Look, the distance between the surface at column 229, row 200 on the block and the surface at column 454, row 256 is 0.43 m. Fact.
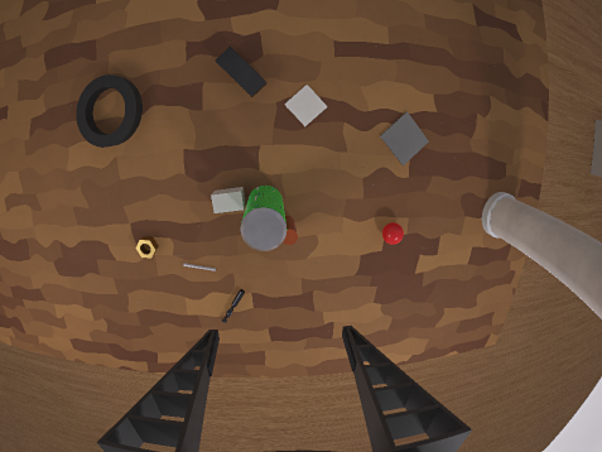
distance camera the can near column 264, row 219 roughly 0.332 m
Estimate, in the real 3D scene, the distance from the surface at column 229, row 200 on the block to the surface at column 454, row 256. 0.43 m
